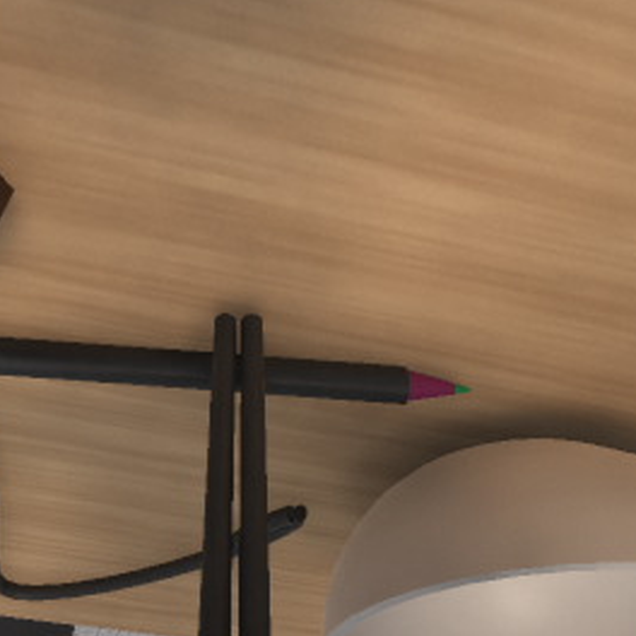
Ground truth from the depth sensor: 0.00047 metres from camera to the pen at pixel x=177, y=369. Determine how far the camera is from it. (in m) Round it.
Roughly 0.12 metres. The 0.00047 metres figure must have the wrong number or unit.
